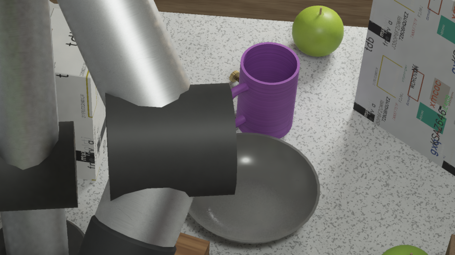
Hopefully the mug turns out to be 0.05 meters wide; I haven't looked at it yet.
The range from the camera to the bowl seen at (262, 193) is 1.41 meters.
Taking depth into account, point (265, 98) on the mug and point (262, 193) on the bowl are 0.11 meters apart.
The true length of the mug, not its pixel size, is 0.1 meters.
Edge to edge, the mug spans 0.07 meters.
